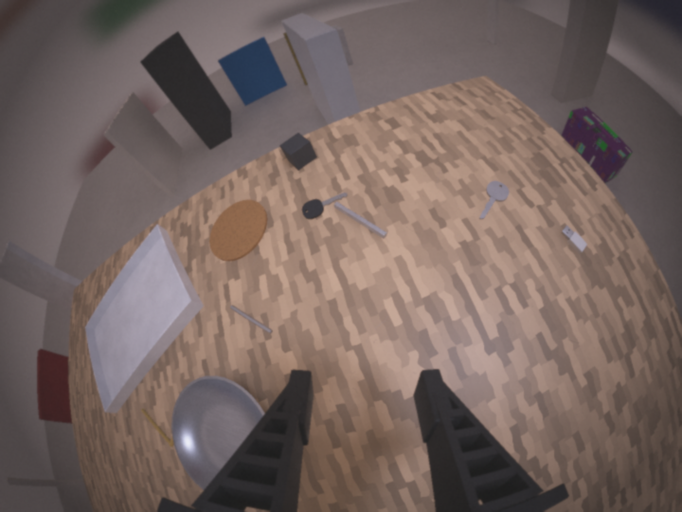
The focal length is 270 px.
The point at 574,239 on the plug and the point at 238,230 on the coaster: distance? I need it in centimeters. 40.3
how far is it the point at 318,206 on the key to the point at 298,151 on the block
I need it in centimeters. 8.4
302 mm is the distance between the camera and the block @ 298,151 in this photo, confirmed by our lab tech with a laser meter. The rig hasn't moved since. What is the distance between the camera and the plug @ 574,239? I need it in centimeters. 19.3
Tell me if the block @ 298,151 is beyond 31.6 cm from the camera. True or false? False
